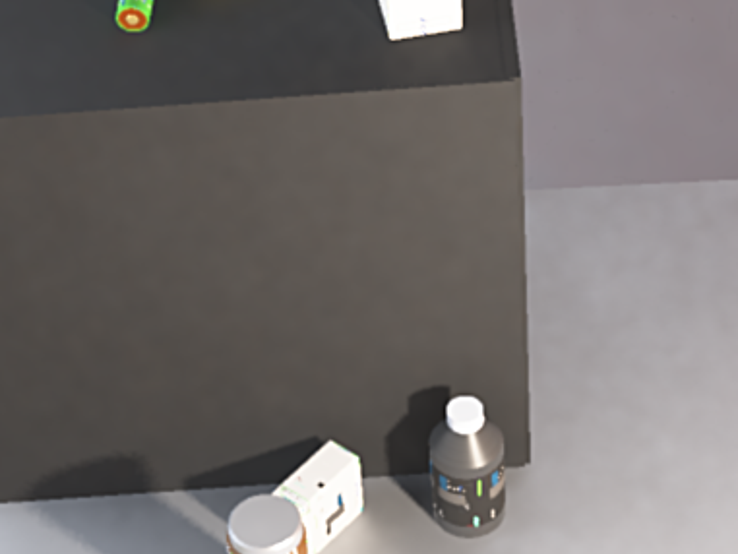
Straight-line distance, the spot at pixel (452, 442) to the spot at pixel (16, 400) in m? Straight-line distance, the spot at pixel (452, 442) to the spot at pixel (16, 400): 0.38 m.
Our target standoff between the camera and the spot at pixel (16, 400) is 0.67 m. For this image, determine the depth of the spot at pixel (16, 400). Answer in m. The camera is separated from the spot at pixel (16, 400) by 2.68 m.
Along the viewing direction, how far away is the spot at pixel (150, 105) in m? The spot at pixel (150, 105) is at a depth of 2.45 m.
